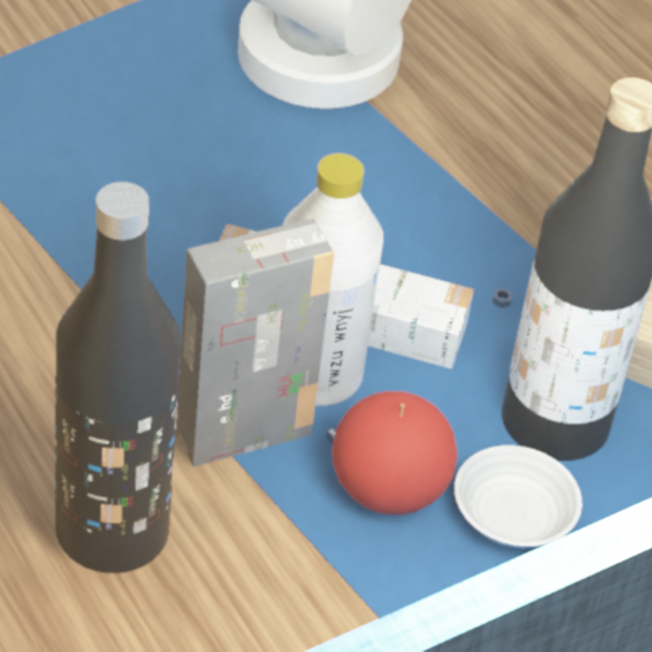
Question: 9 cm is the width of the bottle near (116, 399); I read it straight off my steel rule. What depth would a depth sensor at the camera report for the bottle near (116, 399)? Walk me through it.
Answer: True span: about 9.0 cm (from the question)
Edge pixels: (55, 377), (178, 377)
Apparent span = 178 - 55 = 123 px
Focal length: about 2120 px
Distance from the camera = focal length * true span / apparent span = 2120 * 9.0 / 123 = 155.1 cm
